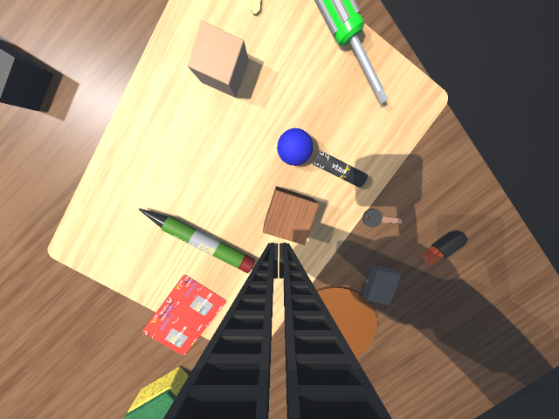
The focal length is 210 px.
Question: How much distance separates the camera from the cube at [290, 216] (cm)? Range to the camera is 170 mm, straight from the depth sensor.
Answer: 17

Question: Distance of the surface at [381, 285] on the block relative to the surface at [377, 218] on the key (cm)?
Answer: 6.6

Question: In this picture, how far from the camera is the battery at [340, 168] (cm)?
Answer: 18.6

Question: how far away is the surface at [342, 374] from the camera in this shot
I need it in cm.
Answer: 6.3

